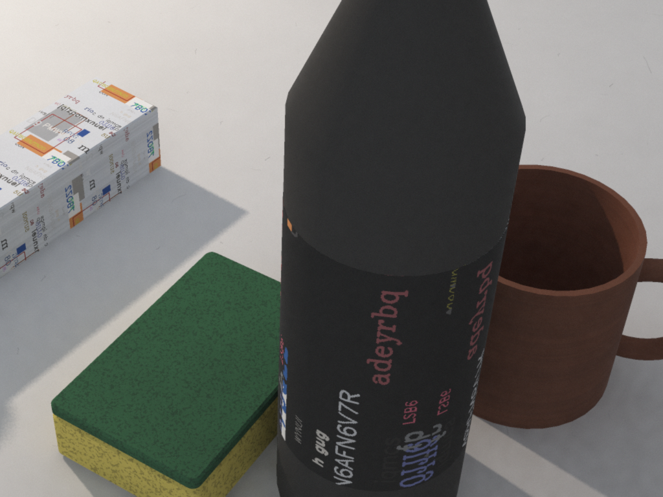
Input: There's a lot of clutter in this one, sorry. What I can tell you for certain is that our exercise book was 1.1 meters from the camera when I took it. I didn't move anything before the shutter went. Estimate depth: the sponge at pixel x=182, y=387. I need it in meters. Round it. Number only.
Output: 0.5
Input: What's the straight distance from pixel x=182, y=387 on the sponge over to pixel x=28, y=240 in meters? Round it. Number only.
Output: 0.14
